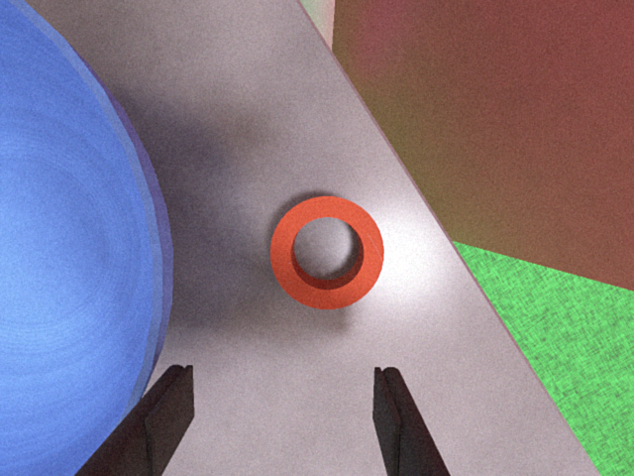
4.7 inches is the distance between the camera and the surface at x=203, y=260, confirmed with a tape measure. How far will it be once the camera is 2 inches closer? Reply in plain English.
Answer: It works out to 2.7 inches.
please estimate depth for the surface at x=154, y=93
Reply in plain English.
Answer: The depth is 4.5 inches.
